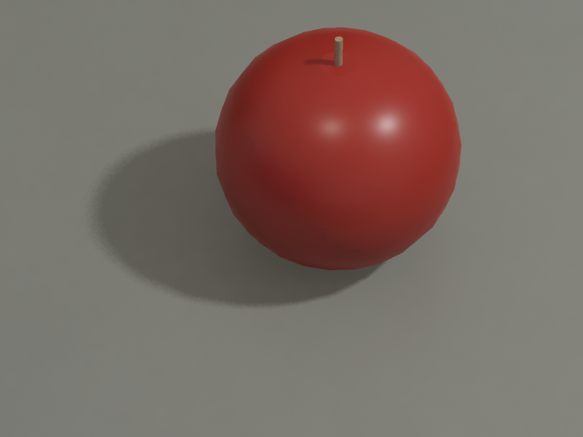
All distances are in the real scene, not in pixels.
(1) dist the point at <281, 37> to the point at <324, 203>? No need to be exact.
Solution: 15 centimeters.
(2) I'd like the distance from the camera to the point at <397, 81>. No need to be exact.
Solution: 50 centimeters.
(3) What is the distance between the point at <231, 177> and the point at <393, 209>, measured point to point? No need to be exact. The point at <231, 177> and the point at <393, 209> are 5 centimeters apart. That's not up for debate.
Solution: 5 centimeters.
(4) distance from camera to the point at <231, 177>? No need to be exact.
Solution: 48 centimeters.
